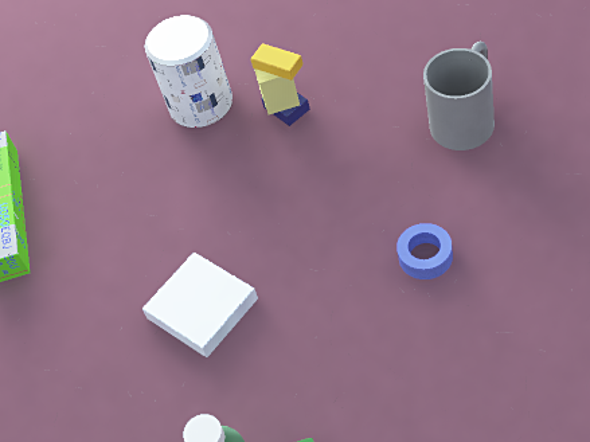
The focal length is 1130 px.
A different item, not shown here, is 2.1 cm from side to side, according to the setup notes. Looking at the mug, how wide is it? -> about 6.8 cm
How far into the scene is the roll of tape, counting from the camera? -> about 108.8 cm
